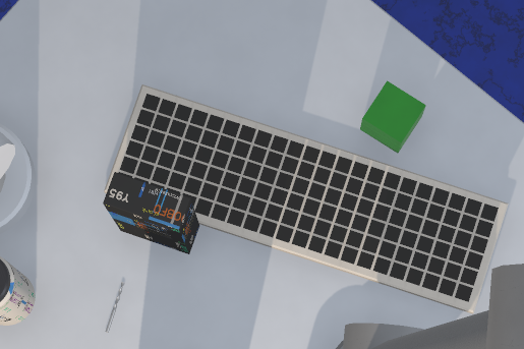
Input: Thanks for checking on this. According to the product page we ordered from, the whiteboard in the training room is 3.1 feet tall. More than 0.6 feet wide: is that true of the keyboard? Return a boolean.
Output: False
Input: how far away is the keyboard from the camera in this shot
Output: 5.4 feet
